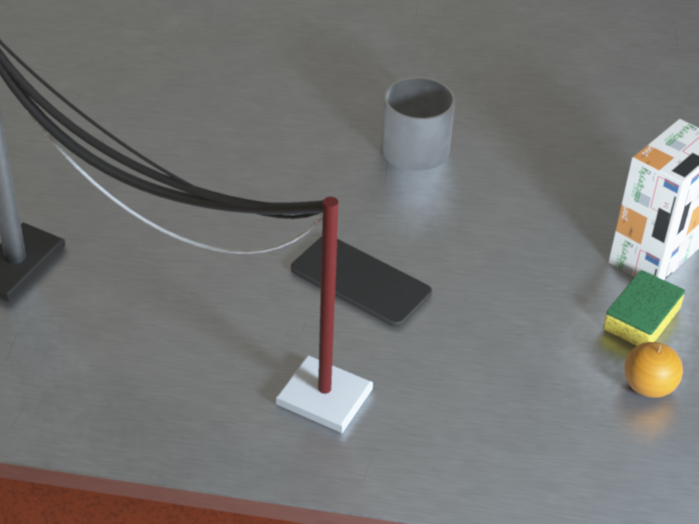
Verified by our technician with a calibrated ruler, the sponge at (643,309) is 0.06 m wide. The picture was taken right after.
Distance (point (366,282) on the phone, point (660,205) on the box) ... 0.34 m.
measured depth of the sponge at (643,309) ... 1.51 m.
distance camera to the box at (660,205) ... 1.5 m.
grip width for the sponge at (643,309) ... 0.06 m.
